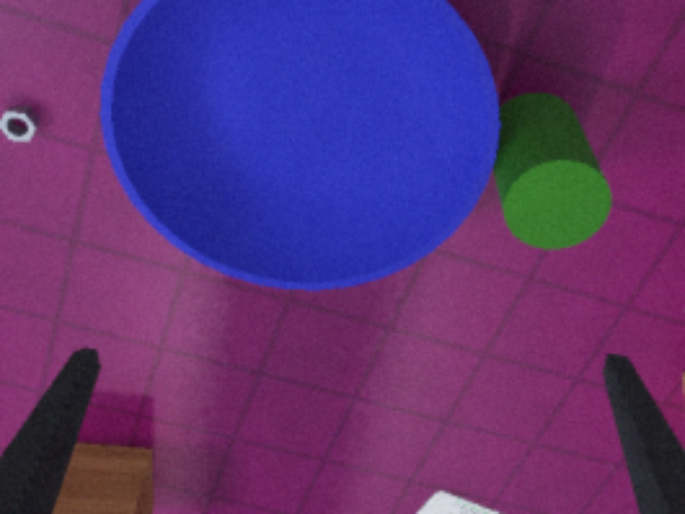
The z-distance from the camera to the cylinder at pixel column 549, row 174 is 8.4 in.
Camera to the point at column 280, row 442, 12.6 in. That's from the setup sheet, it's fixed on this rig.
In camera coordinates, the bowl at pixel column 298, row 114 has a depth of 9.1 in.
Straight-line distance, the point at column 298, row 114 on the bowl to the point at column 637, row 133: 3.9 in.
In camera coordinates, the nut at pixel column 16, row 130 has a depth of 9.4 in.
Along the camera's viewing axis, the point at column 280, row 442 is 12.6 in out.
